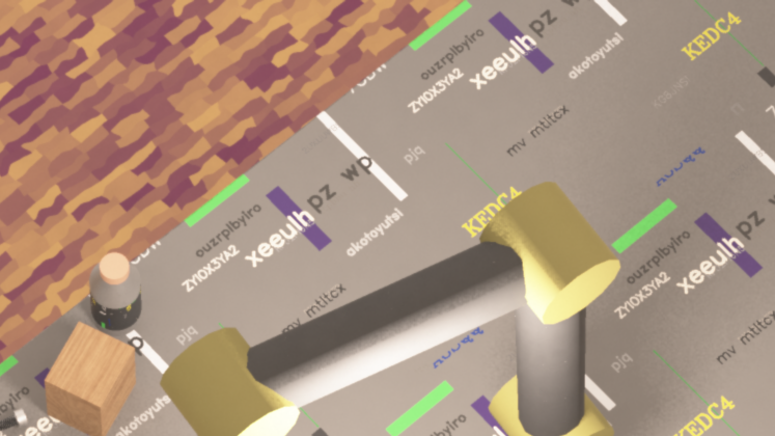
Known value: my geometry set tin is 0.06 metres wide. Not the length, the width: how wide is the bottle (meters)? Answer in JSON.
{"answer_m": 0.05}
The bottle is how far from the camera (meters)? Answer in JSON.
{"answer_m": 4.04}
